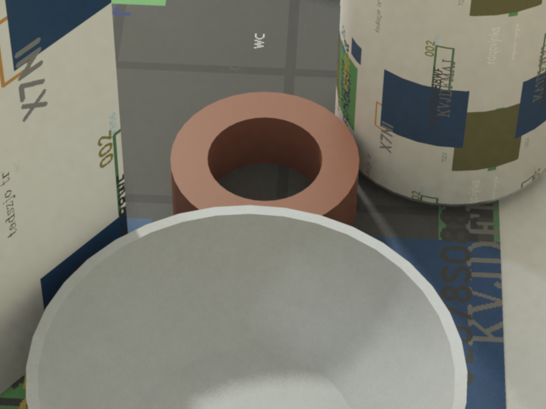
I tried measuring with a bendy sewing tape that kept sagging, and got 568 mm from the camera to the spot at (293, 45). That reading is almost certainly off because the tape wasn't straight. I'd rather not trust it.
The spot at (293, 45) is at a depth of 596 mm.
